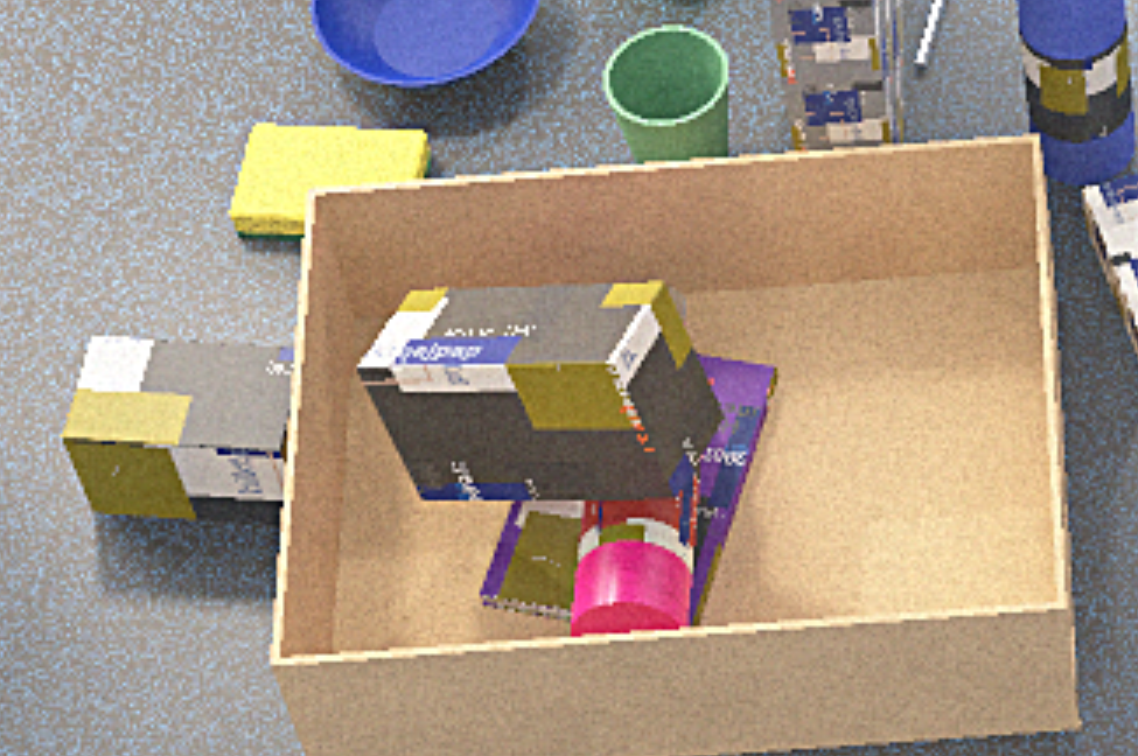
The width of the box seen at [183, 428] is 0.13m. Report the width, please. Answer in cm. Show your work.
Actual size = 13.0 cm (as stated)
So the width is 13.0 cm.
